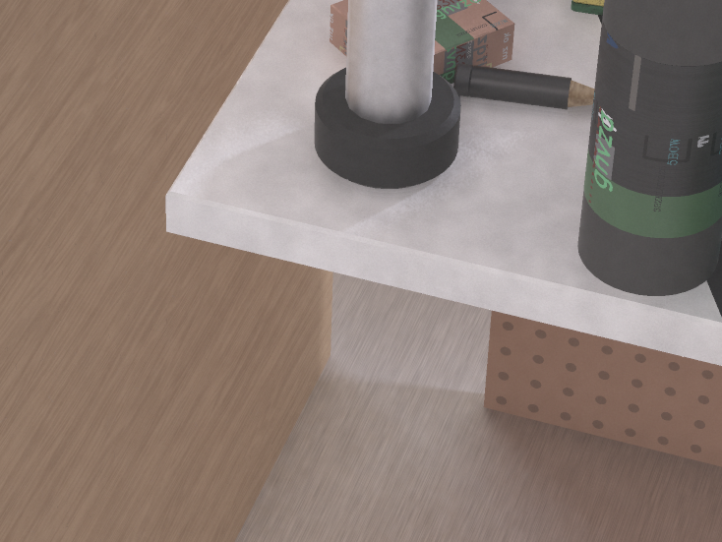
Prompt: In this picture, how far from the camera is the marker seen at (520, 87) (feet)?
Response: about 4.9 ft

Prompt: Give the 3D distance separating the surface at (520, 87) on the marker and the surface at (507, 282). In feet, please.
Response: about 0.5 ft

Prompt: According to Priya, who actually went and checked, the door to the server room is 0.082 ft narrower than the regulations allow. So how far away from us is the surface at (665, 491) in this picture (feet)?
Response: about 8.4 ft

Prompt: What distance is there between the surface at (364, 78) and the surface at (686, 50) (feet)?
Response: about 0.7 ft

